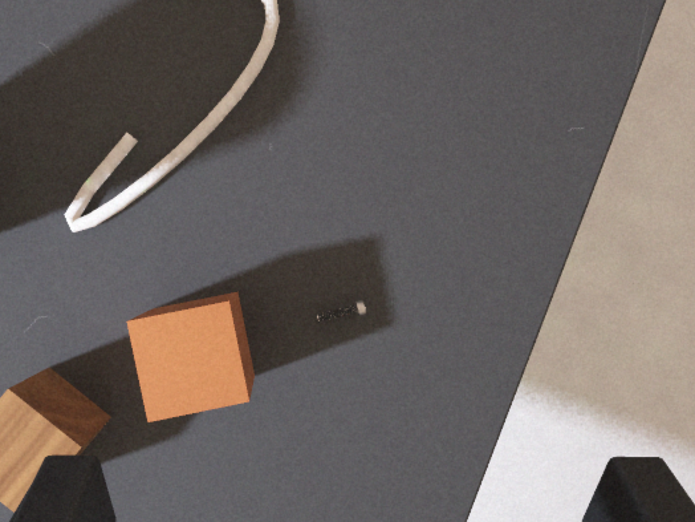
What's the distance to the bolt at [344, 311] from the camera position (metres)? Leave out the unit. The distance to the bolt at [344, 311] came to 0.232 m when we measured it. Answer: 0.232
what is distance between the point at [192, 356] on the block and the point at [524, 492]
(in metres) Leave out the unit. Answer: 0.888
